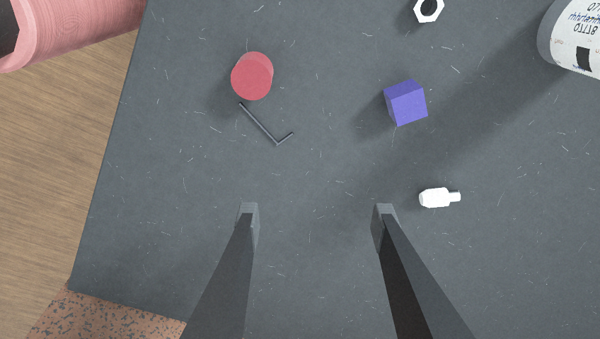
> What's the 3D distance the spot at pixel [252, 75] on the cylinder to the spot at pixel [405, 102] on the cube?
around 121 millimetres
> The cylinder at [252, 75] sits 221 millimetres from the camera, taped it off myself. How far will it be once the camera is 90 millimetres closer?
131 millimetres
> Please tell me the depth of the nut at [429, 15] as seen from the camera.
around 220 millimetres
